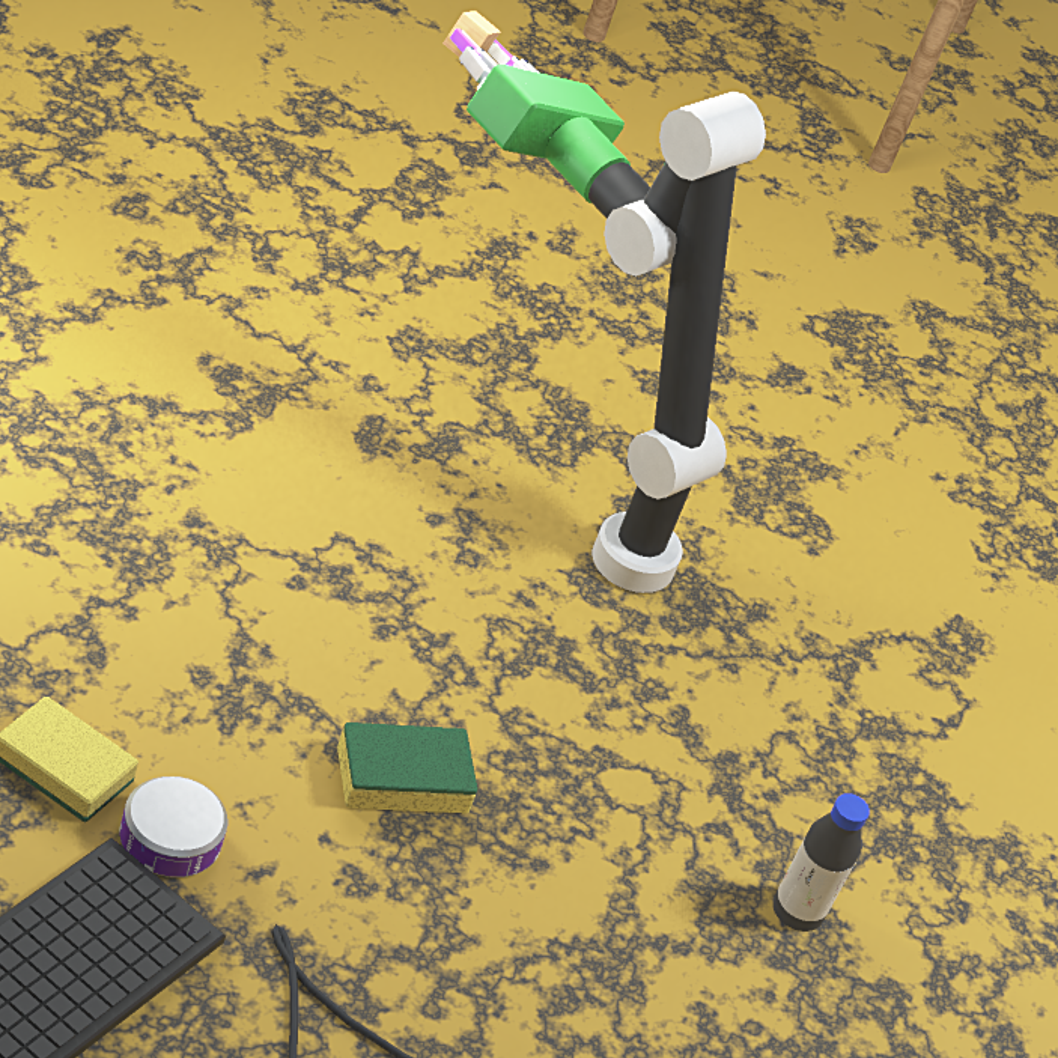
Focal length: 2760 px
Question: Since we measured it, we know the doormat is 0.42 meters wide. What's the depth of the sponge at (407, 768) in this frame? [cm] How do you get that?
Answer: Physical size: about 11.6 cm
Opposite edges: (341, 764), (473, 770)
Size in pixels = sqrt((473 - 341)^2 + (770 - 764)^2) = 132 px
Depth = focal length * physical size / size in pixels = 2760 * 11.6 / 132 = 242.5 cm
